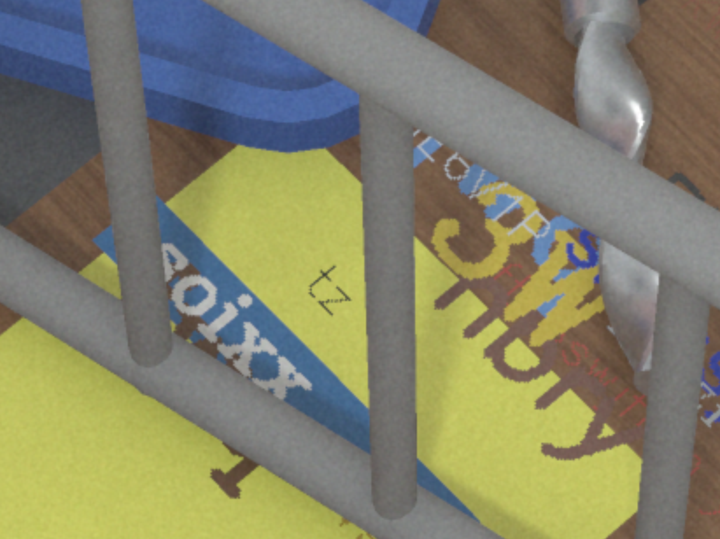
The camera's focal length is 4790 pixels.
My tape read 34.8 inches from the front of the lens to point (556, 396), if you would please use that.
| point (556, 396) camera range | 34.8 inches |
